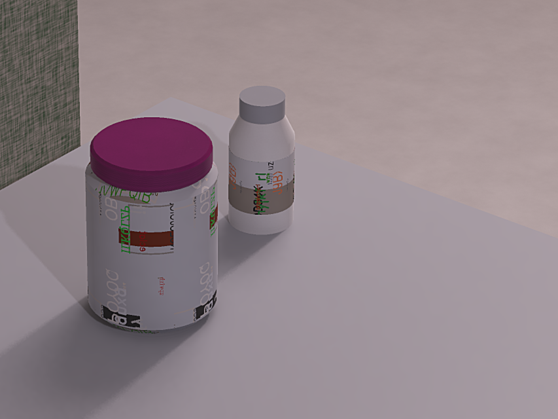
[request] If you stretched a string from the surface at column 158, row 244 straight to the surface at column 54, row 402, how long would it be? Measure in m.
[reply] 0.12m
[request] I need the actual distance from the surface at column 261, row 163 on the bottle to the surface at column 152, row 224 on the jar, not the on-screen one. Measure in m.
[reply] 0.15m
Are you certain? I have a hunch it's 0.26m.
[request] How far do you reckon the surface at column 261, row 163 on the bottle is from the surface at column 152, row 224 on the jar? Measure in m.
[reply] 0.15m
